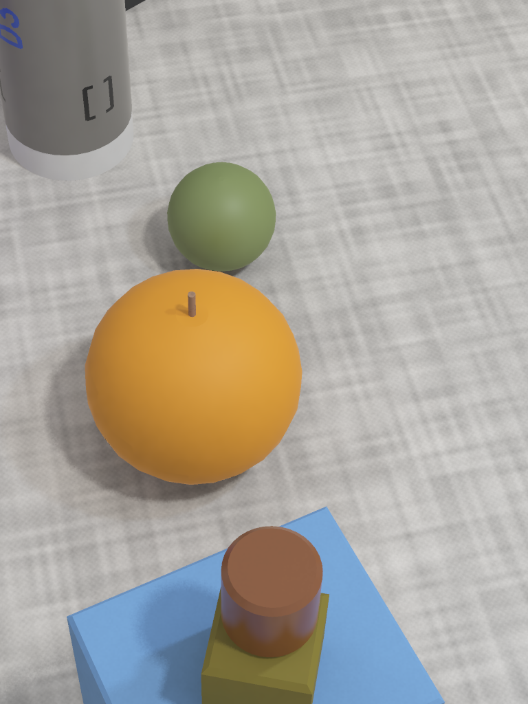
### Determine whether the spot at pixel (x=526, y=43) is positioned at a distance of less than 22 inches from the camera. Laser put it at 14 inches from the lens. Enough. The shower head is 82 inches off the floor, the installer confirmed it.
Yes.

